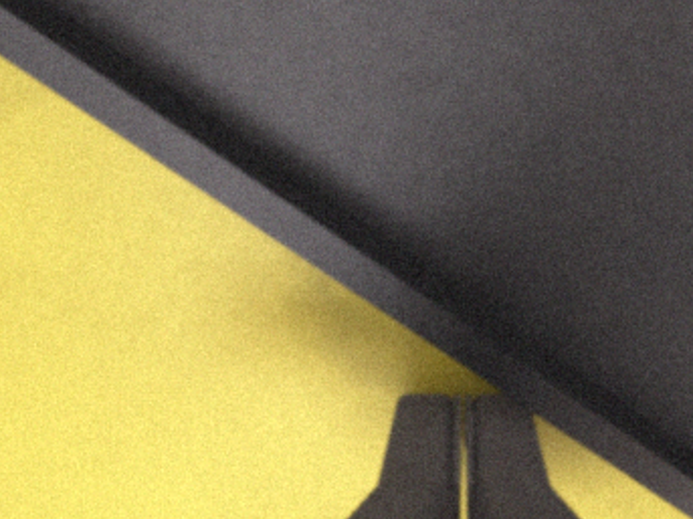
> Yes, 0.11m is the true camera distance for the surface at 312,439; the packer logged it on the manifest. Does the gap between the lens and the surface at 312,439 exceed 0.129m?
no
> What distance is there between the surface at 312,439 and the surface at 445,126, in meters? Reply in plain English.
I get 0.053m.
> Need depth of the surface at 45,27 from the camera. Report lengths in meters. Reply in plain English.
The depth is 0.077m.
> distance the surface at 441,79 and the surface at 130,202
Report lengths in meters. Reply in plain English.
I get 0.043m.
